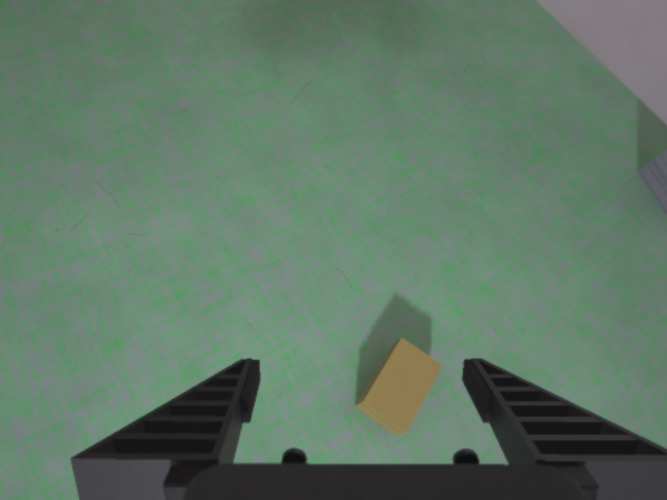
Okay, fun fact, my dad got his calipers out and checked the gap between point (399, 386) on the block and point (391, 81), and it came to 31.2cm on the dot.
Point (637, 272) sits 41.3cm from the camera.
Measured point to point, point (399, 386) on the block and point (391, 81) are 31.2cm apart.
